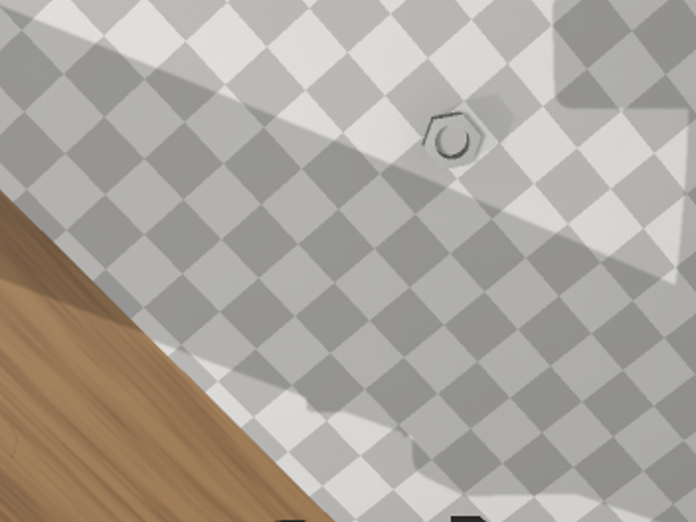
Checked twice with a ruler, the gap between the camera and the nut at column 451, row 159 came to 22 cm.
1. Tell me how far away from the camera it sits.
22 cm.
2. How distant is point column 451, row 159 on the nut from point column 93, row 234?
9.4 cm.
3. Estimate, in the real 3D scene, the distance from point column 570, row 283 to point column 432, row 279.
3.7 cm.
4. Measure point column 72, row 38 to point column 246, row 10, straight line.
4.3 cm.
